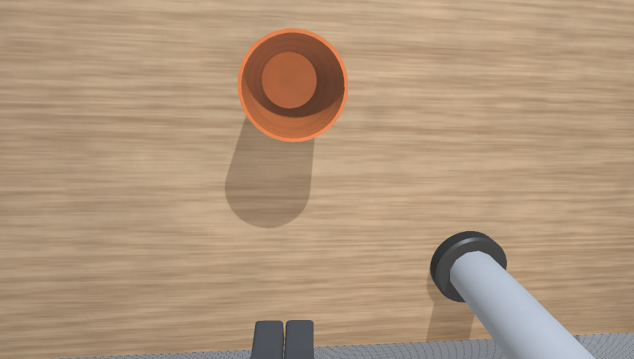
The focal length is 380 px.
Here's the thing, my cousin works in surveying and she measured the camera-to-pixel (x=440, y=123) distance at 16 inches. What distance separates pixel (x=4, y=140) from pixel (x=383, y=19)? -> Around 15 inches.
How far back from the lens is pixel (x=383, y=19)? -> Around 14.5 inches.
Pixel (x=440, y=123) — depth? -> 16 inches.
